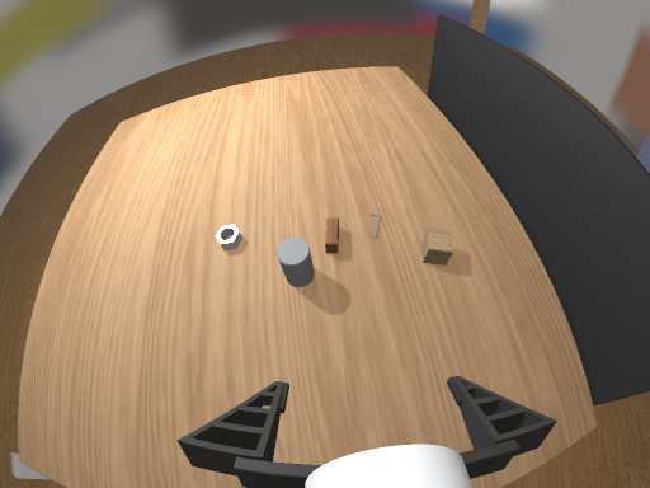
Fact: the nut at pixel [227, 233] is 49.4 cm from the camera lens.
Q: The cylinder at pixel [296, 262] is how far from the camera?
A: 37.6 cm
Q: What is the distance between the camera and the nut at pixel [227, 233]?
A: 49.4 cm
